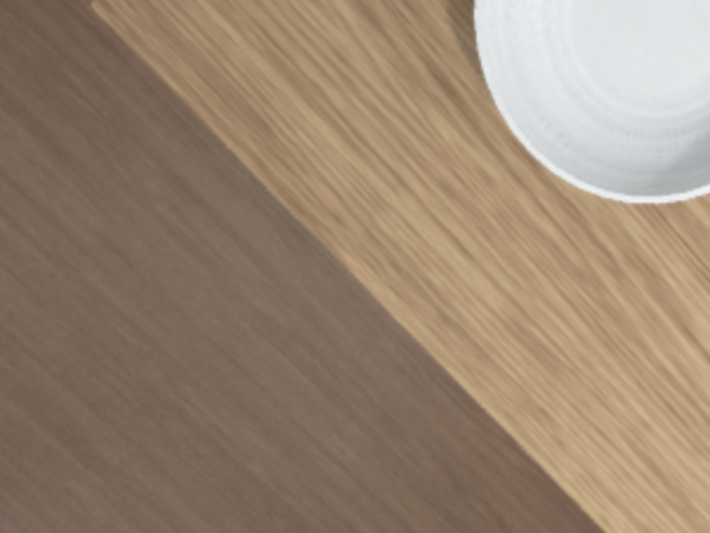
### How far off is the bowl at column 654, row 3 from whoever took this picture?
approximately 34.3 cm

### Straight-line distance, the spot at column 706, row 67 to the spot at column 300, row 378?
approximately 156.4 cm

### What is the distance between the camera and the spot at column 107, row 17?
approximately 50.8 cm

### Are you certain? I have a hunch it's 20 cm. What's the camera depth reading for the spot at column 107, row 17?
approximately 50.8 cm

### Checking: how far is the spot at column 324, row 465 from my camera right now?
approximately 192.4 cm

